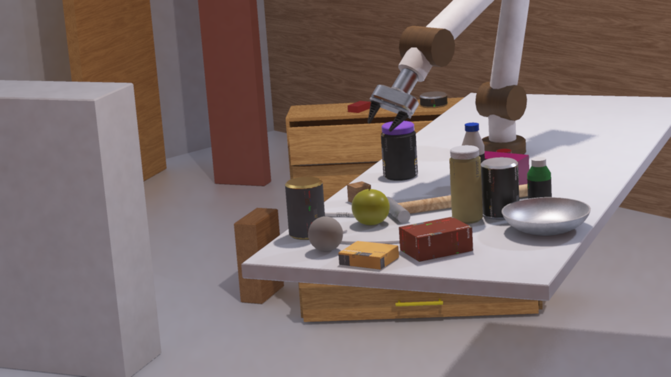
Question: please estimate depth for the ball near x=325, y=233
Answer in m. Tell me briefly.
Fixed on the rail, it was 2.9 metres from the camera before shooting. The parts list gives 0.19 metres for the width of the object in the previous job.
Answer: 2.9 metres from the camera.

